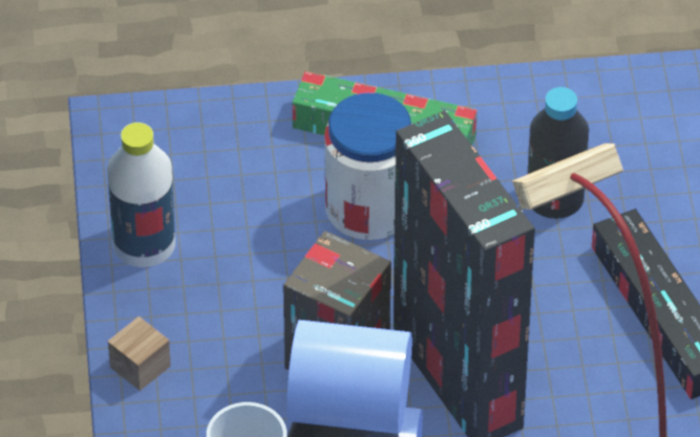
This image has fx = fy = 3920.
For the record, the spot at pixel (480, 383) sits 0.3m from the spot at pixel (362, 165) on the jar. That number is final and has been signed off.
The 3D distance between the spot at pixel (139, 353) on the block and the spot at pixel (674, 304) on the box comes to 0.6m.
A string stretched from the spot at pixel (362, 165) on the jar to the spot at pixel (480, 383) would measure 0.3m.
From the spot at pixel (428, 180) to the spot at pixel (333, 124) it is 0.3m.
